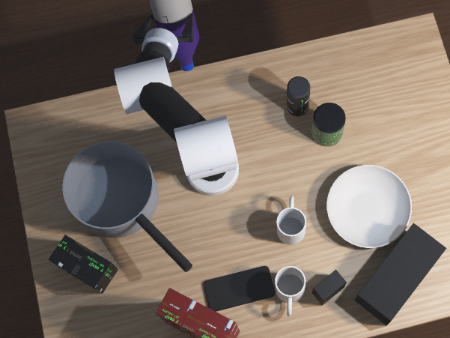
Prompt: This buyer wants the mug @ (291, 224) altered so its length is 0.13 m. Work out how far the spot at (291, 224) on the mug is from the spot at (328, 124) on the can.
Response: About 0.25 m

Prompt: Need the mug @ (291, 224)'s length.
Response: About 0.11 m

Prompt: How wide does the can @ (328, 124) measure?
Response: About 0.07 m

